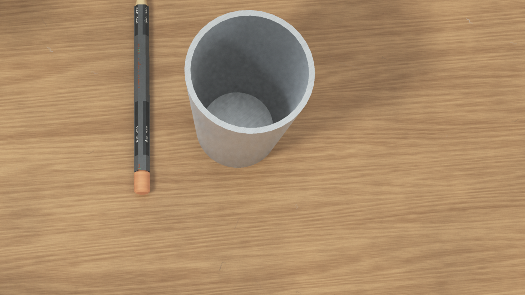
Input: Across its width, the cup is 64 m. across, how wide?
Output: I think there's been a mix-up: it looks like 64 mm, not 64 m.
